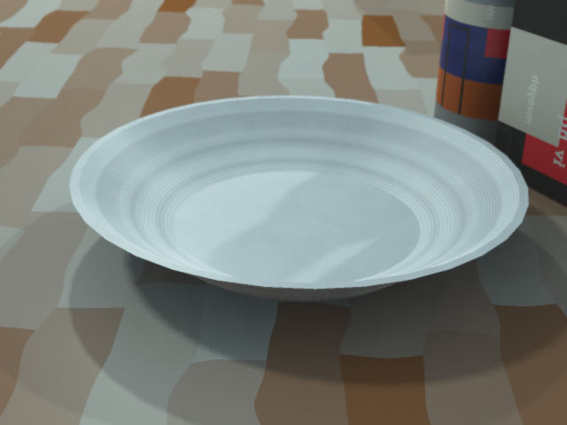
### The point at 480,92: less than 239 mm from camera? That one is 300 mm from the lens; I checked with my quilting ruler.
no

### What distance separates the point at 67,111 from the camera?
336 mm

